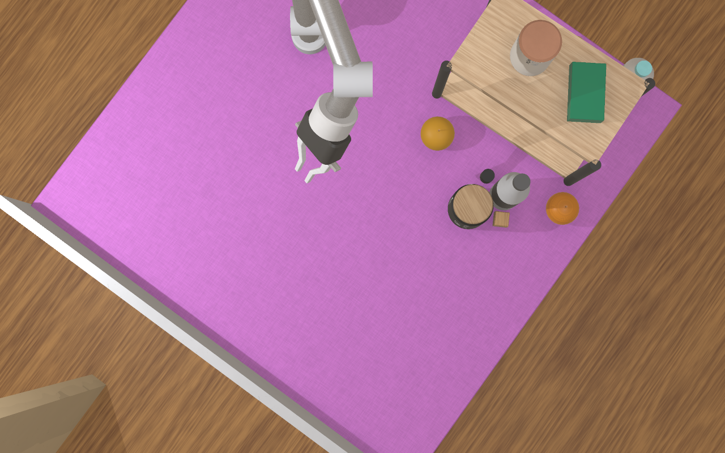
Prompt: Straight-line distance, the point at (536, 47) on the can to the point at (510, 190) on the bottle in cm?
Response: Roughly 28 cm.

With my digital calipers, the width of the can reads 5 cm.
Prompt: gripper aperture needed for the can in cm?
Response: 5 cm.

